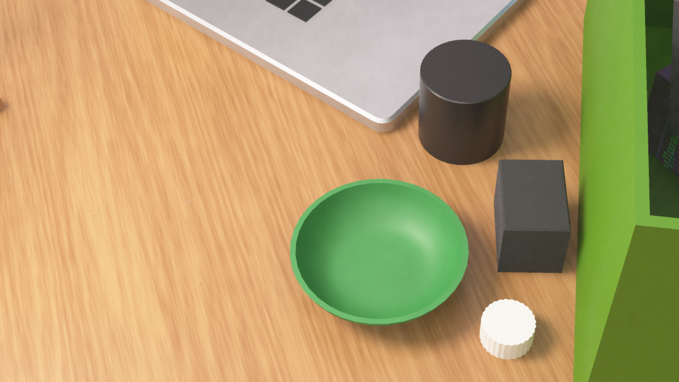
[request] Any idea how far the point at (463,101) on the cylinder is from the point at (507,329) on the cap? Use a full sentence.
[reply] From the point at (463,101) on the cylinder to the point at (507,329) on the cap it is 0.129 meters.
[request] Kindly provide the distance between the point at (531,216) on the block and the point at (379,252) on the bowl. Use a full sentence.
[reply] From the point at (531,216) on the block to the point at (379,252) on the bowl it is 0.087 meters.
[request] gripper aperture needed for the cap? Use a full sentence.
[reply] For the cap, the width is 0.027 meters.
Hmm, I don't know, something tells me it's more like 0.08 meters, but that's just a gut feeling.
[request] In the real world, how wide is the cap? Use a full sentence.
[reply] The true width of the cap is 0.027 meters.
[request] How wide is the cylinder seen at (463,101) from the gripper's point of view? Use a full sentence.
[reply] The cylinder seen at (463,101) has a width of 0.05 meters.
